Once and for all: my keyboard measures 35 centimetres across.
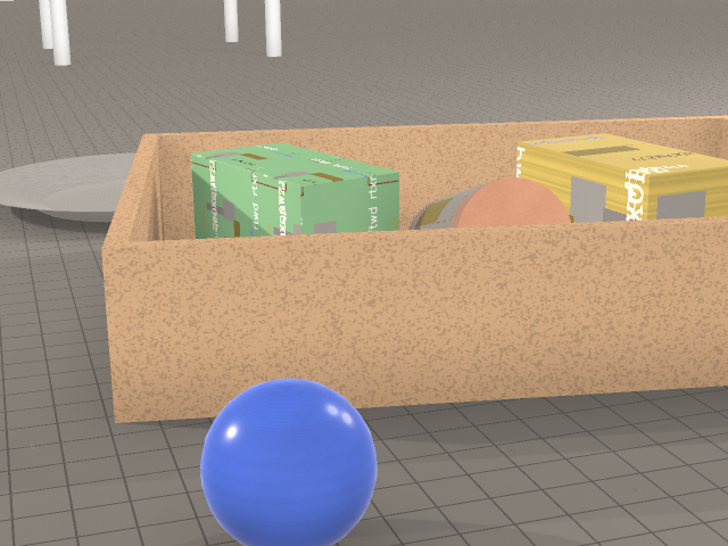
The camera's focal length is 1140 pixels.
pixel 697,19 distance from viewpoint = 298 centimetres.
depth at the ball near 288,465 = 34 centimetres.
